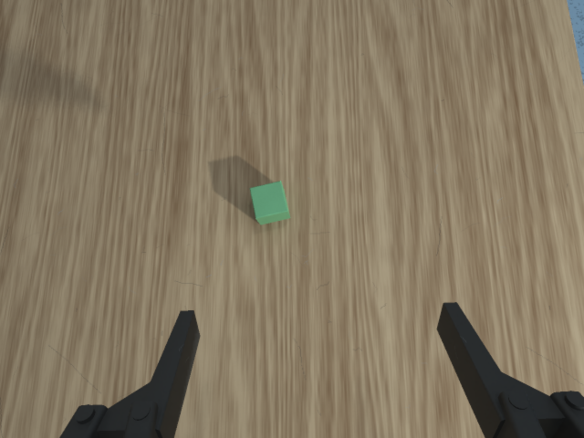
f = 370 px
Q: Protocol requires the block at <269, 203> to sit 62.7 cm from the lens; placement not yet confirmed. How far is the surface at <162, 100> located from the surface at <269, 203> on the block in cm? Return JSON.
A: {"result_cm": 13.5}
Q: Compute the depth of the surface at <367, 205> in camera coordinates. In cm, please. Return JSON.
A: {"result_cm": 26.9}
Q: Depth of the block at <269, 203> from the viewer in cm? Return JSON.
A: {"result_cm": 25.2}
